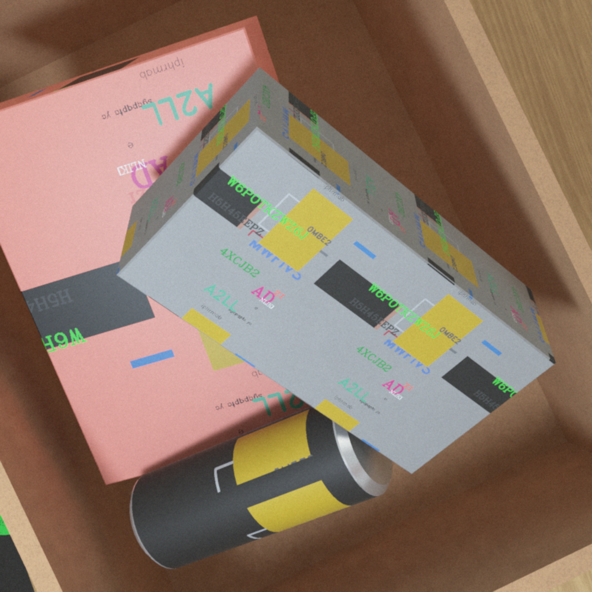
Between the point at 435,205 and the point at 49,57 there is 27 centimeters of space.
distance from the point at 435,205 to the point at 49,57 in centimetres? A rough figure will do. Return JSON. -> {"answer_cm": 27}
